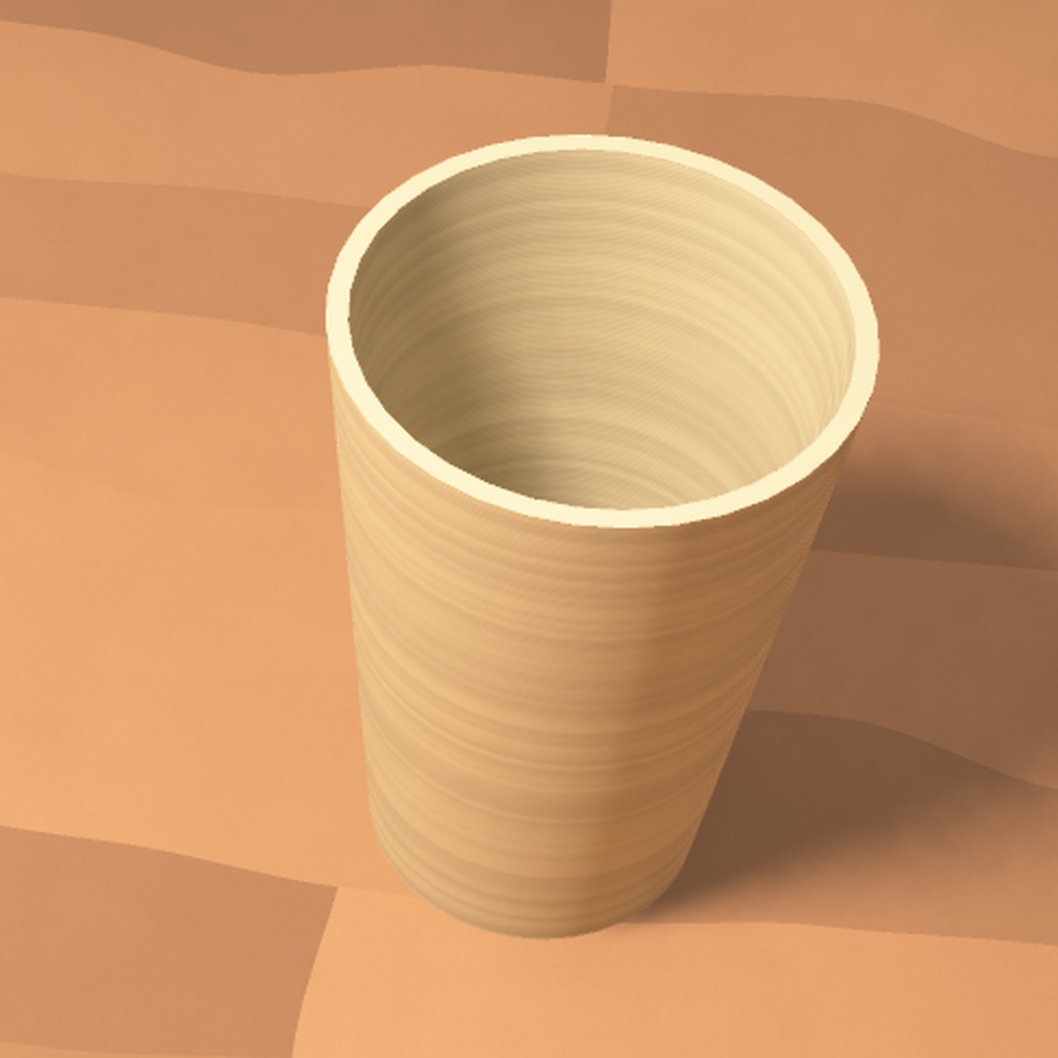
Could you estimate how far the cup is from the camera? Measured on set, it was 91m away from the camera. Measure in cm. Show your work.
91m can't be right, so I'll go by the picture.
Actual size ≈ 6.7 cm
Endpoints: (337, 440), (781, 617)
Apparent size = √((781 - 337)² + (617 - 440)²) = 478 px
Focal length ≈ 3330 px
Depth = focal length · actual size / apparent size = 3330 · 6.7 / 478 = 46.7 cm
